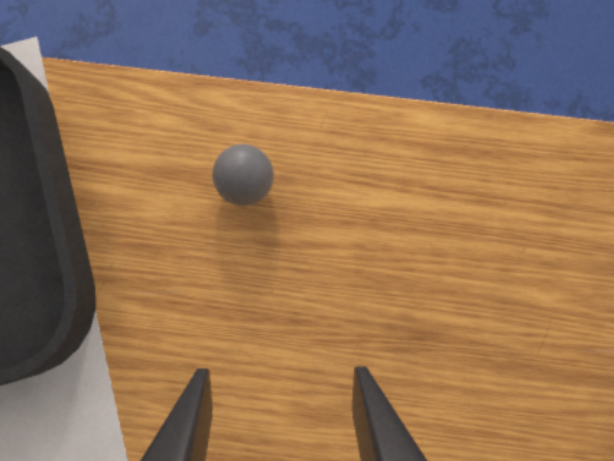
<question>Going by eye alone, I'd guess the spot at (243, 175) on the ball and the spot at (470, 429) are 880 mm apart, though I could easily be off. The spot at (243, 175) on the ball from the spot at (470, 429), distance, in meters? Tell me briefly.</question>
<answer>Close to 0.23 m.</answer>
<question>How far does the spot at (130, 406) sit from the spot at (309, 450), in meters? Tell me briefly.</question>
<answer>Close to 0.127 m.</answer>
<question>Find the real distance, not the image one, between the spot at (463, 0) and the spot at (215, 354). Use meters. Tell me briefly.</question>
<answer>Straight line: 1.152 m.</answer>
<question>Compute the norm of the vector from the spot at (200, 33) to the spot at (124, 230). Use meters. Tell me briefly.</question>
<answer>Around 0.954 m.</answer>
